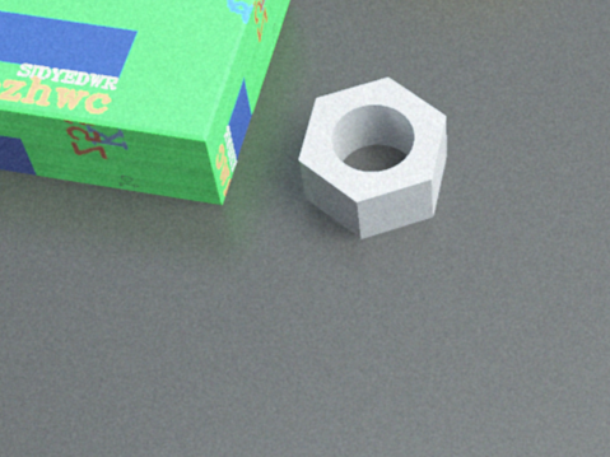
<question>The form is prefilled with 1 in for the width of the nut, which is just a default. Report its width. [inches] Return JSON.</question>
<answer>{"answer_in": 1.4}</answer>
